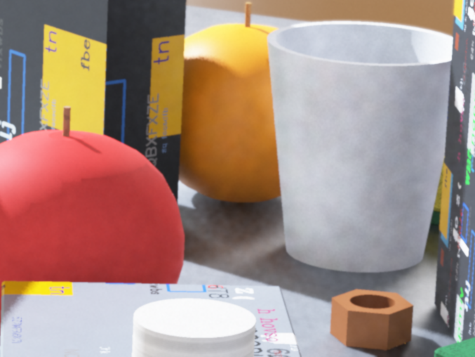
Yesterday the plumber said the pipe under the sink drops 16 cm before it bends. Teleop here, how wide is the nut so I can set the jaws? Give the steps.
Depth ~ 95.1 cm
Edge pixels: (331, 316), (412, 323)
Span in pixels = sqrt((412 - 331)**2 + (323 - 316)**2) = 81 px
Focal length ~ 2650 px
True span = depth * span in pixels / focal length = 95.1 * 81 / 2650 = 2.9 cm
